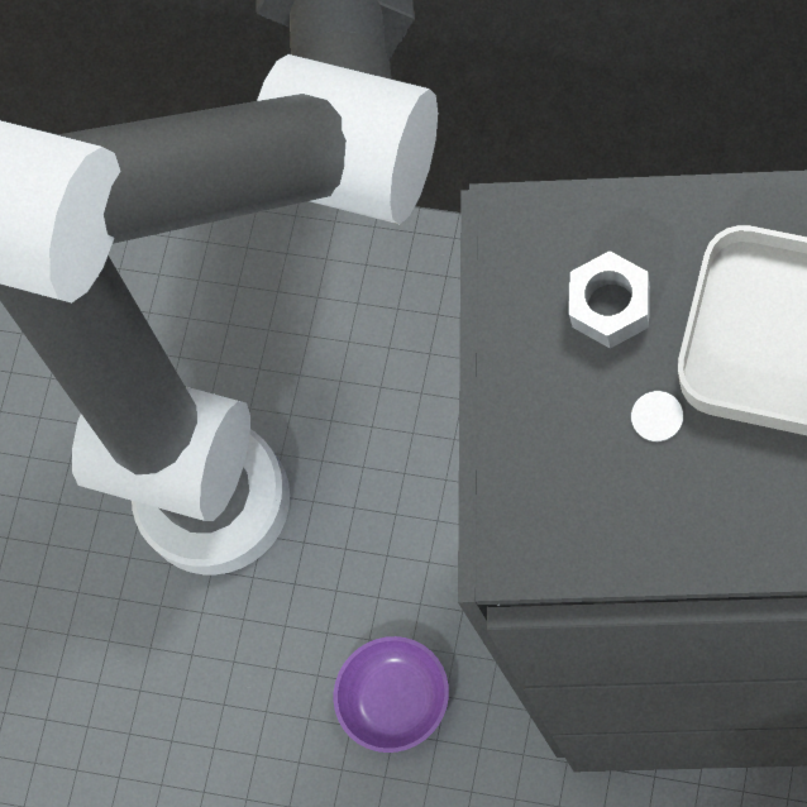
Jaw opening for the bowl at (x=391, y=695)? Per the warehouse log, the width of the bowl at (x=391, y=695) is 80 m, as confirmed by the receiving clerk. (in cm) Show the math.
80 m can't be right, so I'll go by the picture.
Depth ~ 159.5 cm
Edges: (334, 694), (448, 694)
Size in the image = 448 - 334 = 114 px
Focal length ~ 2280 px
Real size = depth * size in the image / focal length = 159.5 * 114 / 2280 = 8.0 cm
